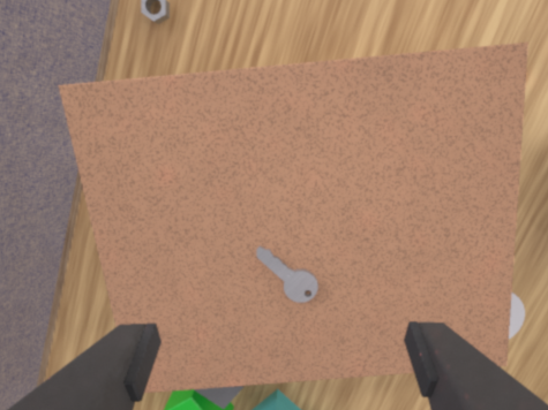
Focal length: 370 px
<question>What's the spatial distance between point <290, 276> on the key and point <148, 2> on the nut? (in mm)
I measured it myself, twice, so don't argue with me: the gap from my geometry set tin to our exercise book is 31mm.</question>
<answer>209</answer>
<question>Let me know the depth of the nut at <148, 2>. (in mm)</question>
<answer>264</answer>
